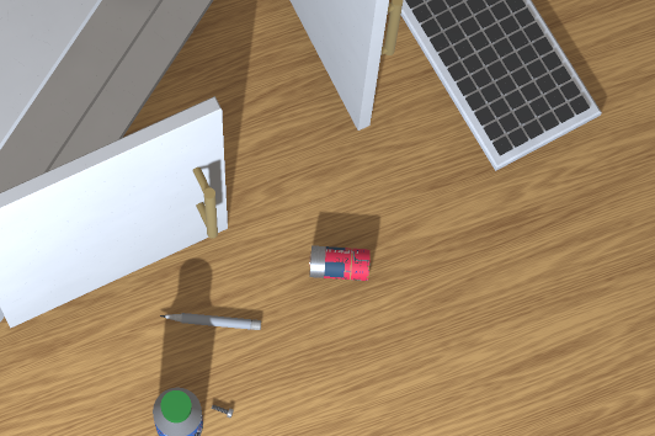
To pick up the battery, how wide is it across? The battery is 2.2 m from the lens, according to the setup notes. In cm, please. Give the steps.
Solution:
Distance from the camera ≈ 220.0 cm (from the question)
Edge pixels: (338, 278), (340, 248)
Apparent span = √((340 - 338)² + (278 - 248)²) = 30 px
Focal length ≈ 2170 px
True span = distance from the camera · apparent span / focal length = 220.0 · 30 / 2170 = 3.0 cm
